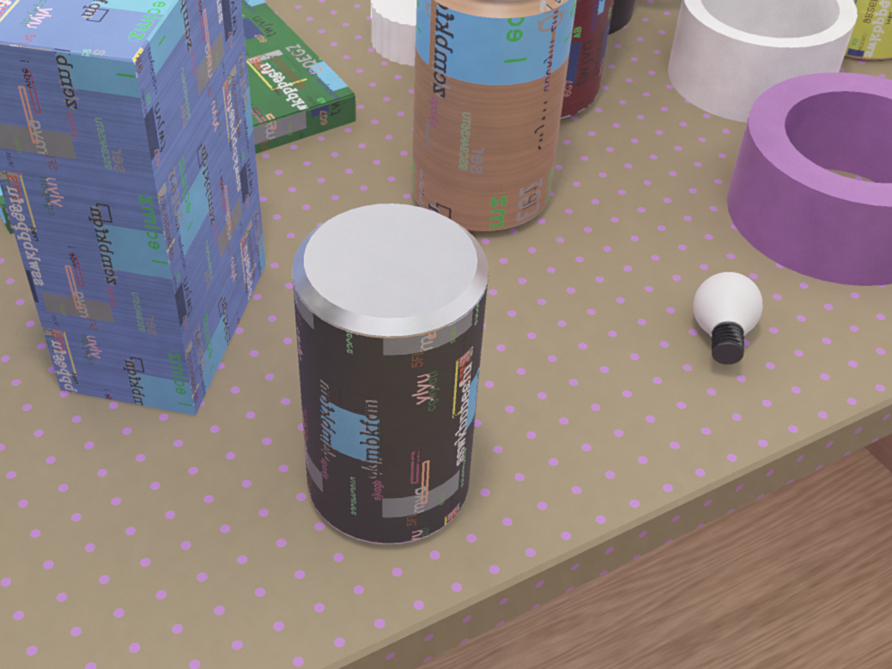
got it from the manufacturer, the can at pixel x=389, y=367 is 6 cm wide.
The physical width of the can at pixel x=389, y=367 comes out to 6 cm.
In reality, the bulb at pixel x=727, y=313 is 3 cm wide.
